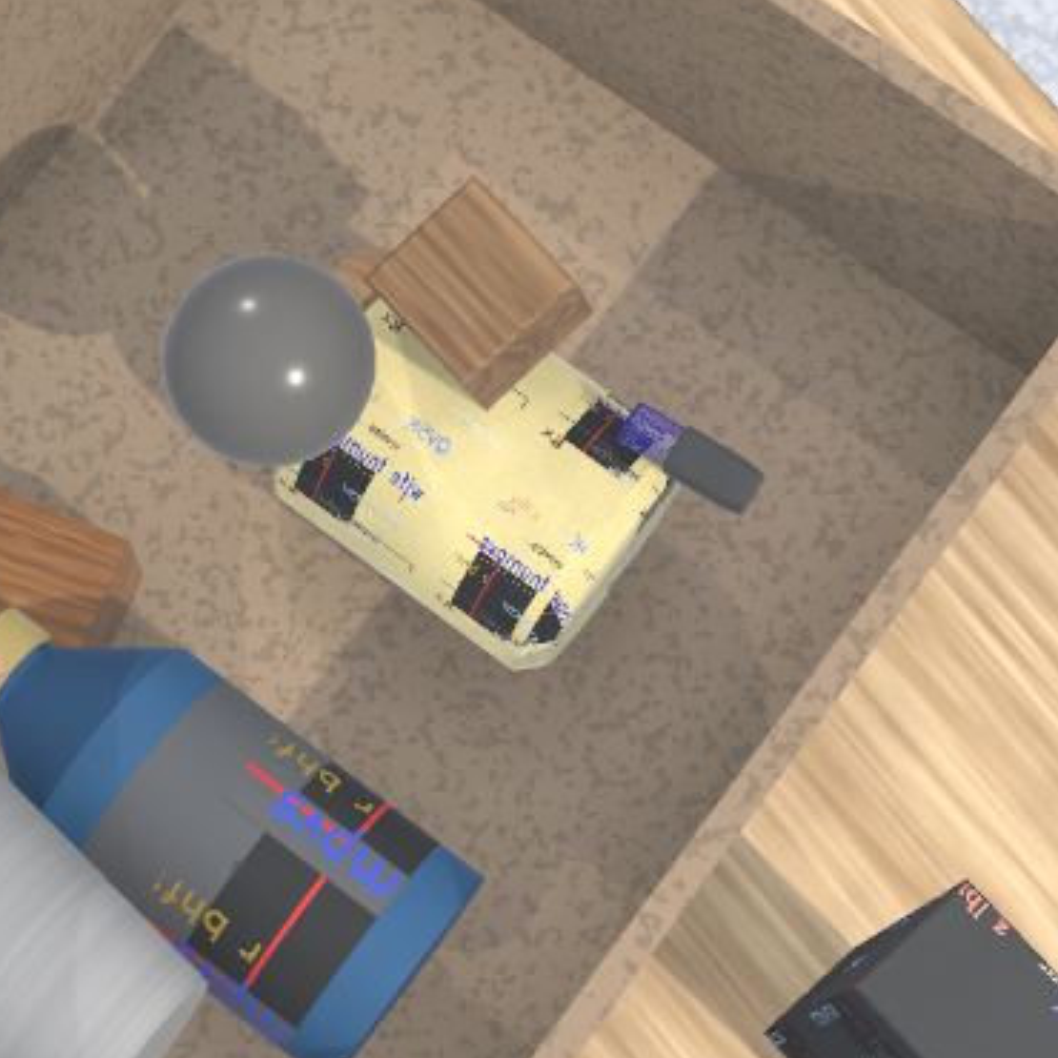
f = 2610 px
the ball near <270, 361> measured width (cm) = 5.5
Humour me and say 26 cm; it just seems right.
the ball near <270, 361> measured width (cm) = 5.5
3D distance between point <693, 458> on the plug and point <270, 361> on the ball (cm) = 12
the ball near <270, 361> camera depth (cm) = 66.3
